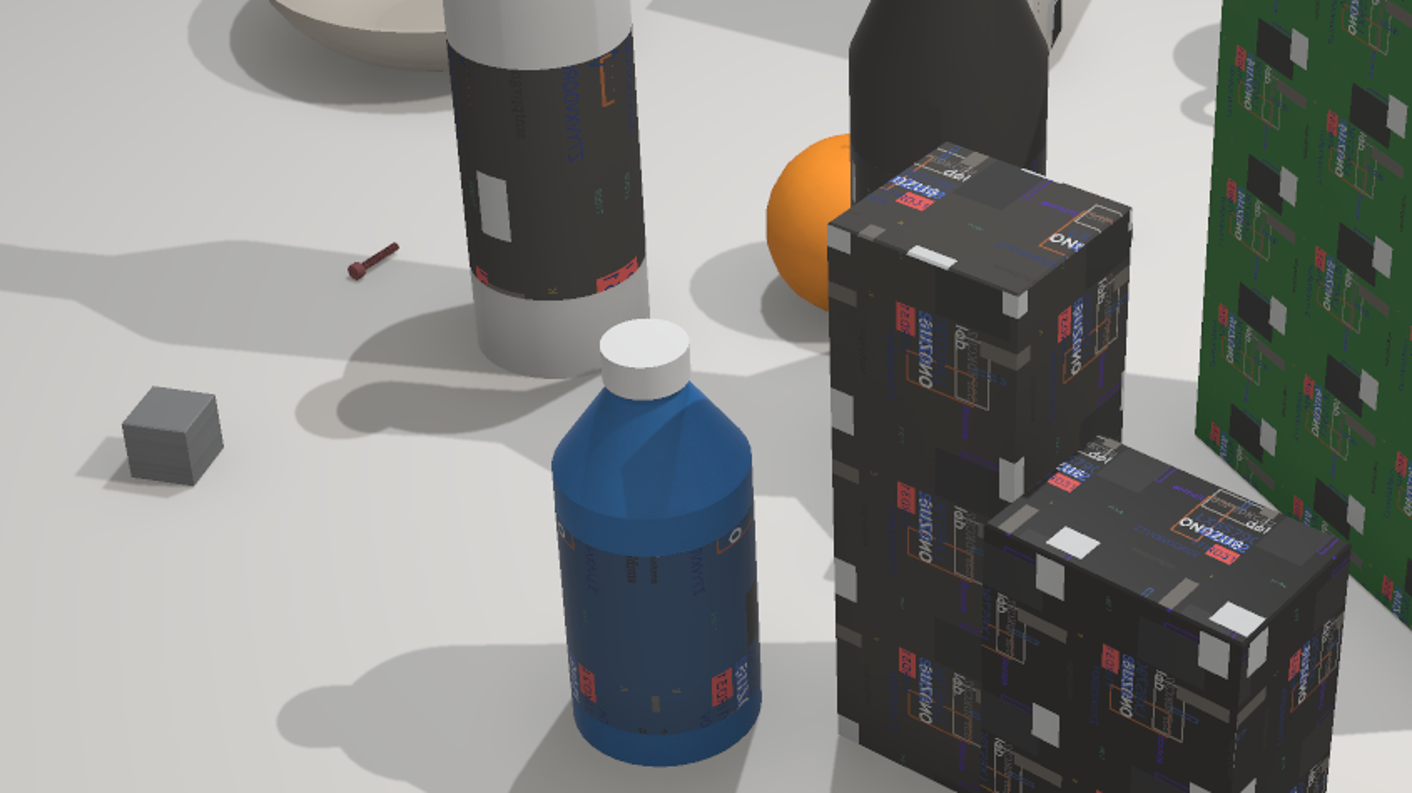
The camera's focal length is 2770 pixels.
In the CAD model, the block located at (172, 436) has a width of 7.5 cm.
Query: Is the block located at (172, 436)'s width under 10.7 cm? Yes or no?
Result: yes
